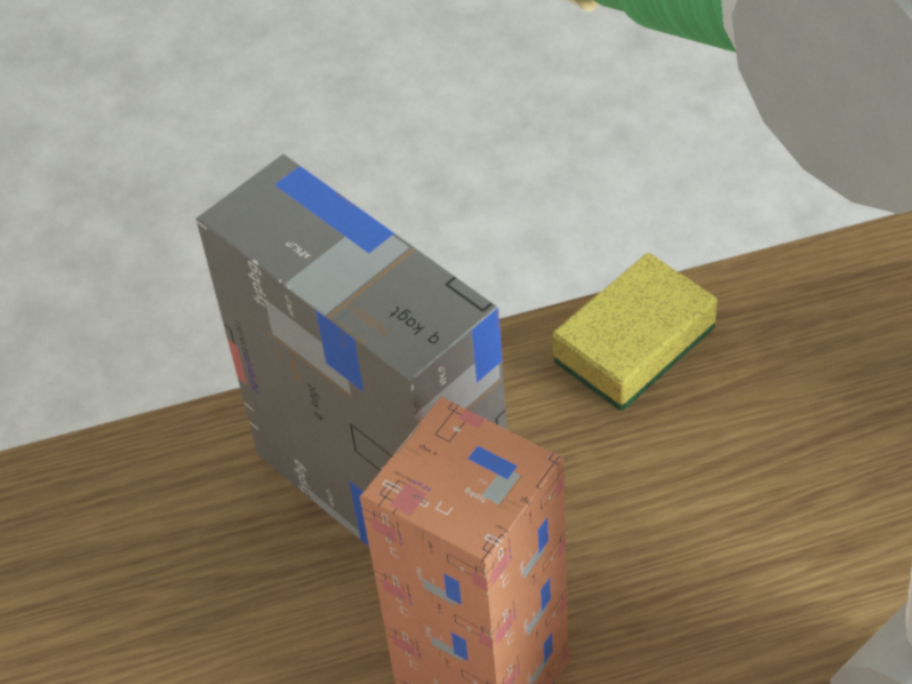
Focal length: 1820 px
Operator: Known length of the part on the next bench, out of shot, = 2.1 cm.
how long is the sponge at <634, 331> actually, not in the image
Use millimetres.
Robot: 94
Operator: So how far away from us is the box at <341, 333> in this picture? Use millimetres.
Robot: 876
